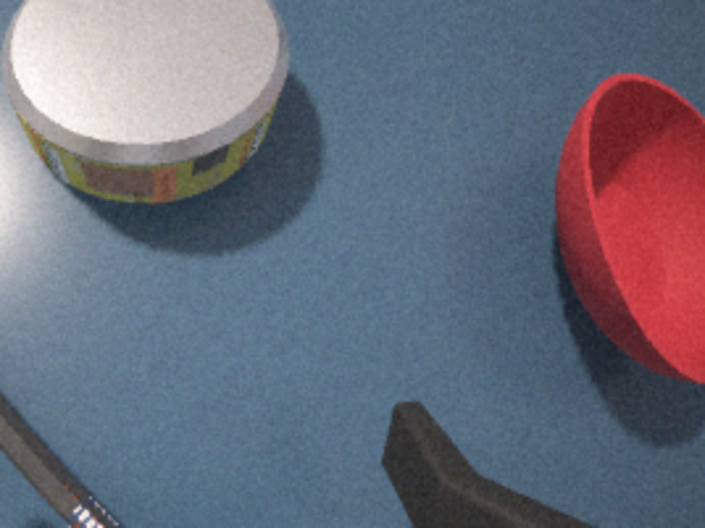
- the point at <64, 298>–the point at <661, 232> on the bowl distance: 24.2cm
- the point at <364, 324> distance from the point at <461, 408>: 4.4cm
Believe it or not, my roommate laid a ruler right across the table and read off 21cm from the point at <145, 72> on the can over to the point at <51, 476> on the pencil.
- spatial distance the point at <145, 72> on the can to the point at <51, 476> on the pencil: 21cm
